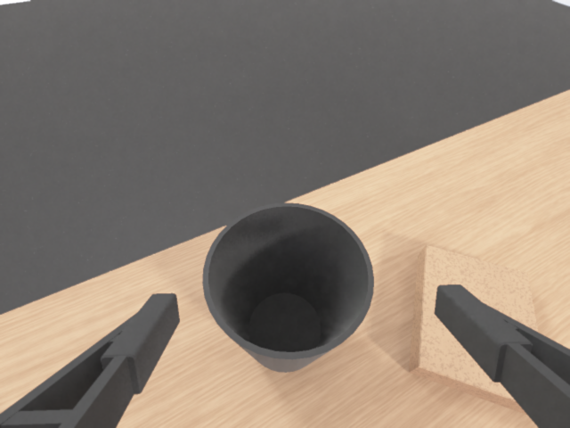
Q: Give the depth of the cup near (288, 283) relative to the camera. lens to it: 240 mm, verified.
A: The answer is 240 mm.
